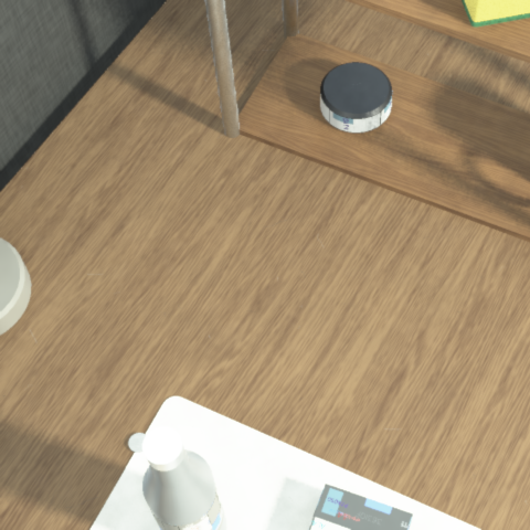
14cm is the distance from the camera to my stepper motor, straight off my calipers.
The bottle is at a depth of 84cm.
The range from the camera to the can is 121cm.
